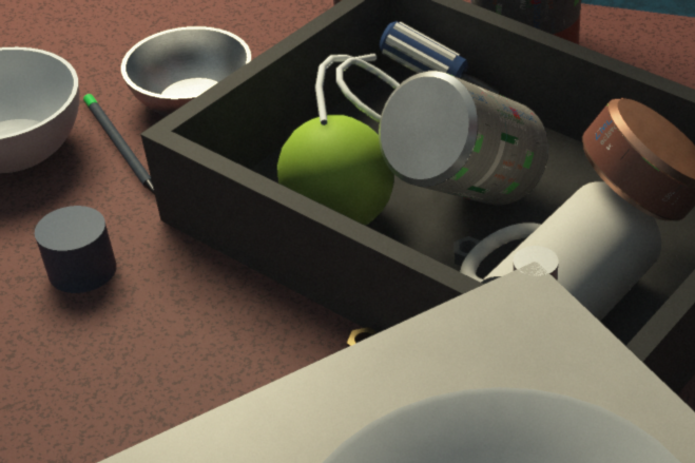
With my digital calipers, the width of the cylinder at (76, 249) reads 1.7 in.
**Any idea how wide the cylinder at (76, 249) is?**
1.7 in.

